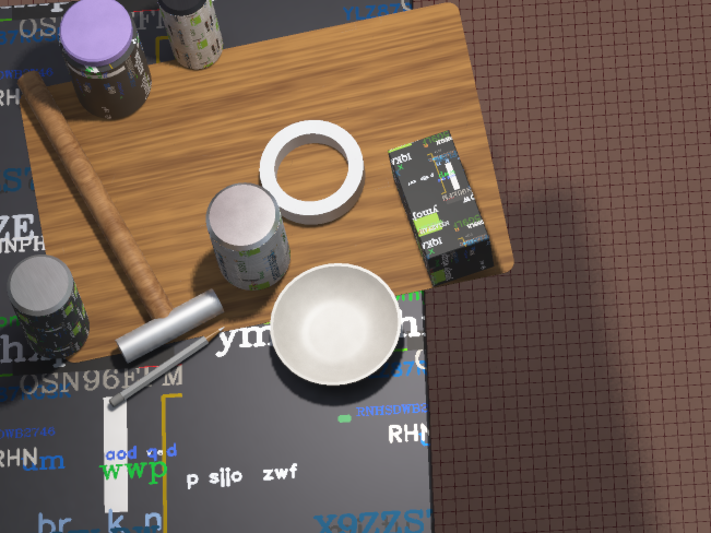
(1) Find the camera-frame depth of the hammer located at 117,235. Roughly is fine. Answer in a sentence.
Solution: Along the camera's viewing axis, the hammer located at 117,235 is 15 feet out.
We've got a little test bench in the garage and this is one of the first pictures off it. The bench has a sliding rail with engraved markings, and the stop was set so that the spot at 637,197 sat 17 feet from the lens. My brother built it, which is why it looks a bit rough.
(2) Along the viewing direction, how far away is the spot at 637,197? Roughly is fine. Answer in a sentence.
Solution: The z-distance from the camera to the spot at 637,197 is 17 feet.
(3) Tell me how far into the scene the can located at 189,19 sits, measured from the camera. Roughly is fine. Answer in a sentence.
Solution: The can located at 189,19 sits 14 feet from the camera.
